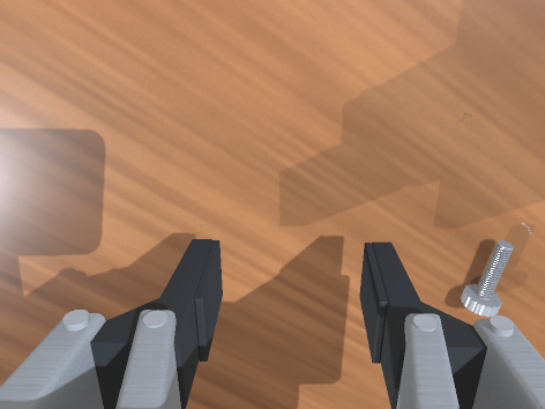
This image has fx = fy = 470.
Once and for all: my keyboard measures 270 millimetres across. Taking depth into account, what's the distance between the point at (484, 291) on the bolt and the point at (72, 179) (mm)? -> 131 millimetres
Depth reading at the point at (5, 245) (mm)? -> 155 millimetres
